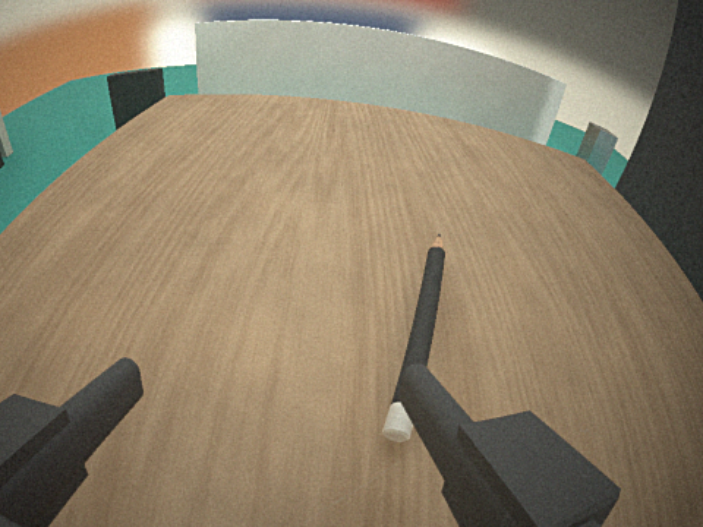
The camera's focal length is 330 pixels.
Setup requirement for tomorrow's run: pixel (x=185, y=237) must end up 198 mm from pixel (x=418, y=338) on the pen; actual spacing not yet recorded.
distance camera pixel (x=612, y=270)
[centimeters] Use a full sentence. In camera coordinates, pixel (x=612, y=270) has a depth of 23.2cm.
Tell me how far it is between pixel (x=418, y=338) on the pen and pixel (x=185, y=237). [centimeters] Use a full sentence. A string stretched from pixel (x=418, y=338) on the pen to pixel (x=185, y=237) would measure 14.3cm.
